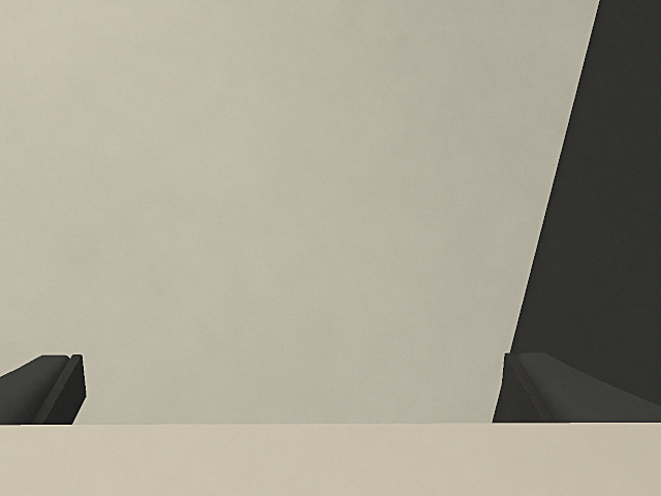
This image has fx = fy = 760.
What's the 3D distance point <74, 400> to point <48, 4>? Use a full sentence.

A straight line from point <74, 400> to point <48, 4> would be 19 cm long.

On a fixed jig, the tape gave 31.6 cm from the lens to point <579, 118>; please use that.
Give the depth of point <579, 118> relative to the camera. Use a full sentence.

The range from the camera to point <579, 118> is 31.6 cm.

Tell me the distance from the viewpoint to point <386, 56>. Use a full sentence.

Measured from the camera, point <386, 56> is 29.9 cm away.

